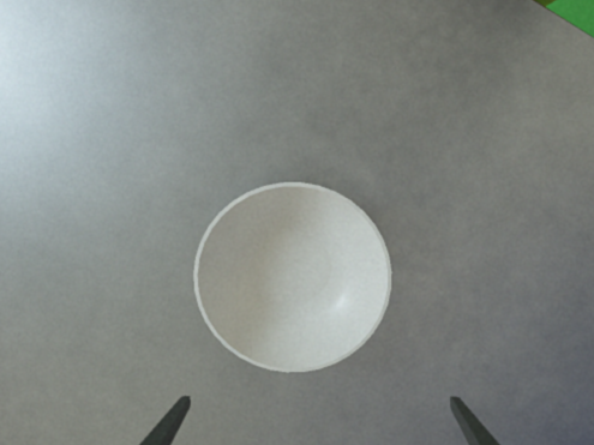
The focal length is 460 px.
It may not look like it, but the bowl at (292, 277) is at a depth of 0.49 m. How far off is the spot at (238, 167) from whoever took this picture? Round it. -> Around 0.48 m.
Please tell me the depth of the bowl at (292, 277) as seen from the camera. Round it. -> 0.49 m.
